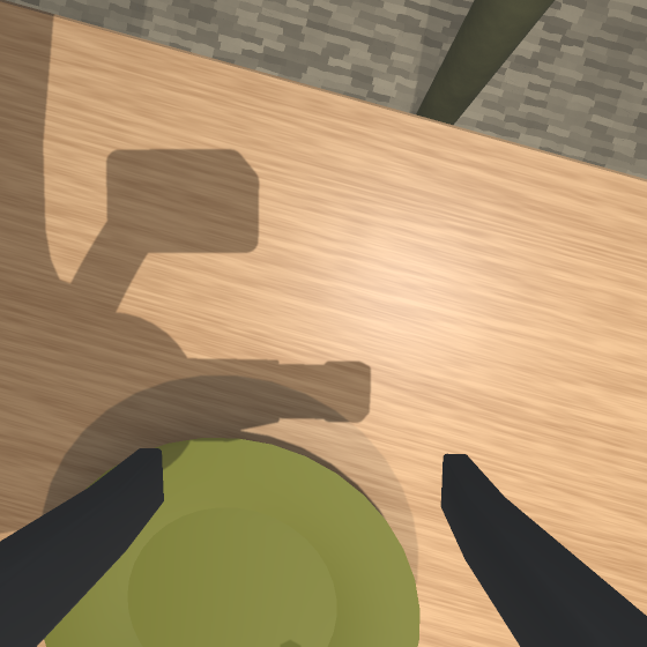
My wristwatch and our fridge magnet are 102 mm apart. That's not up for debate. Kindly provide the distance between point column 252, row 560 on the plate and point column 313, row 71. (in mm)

about 1165 mm

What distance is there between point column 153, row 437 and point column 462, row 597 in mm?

about 214 mm

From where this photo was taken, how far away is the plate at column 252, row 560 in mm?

about 251 mm

